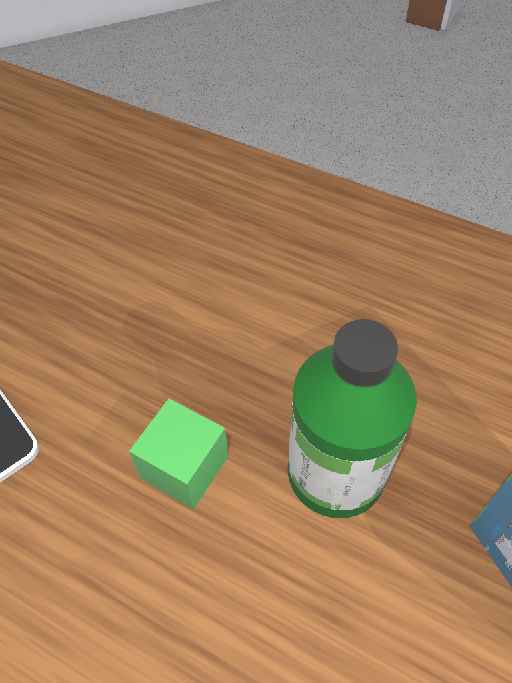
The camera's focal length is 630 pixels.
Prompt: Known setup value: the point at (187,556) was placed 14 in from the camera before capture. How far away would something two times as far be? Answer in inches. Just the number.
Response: 28

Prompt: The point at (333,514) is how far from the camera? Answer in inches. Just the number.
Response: 14.3

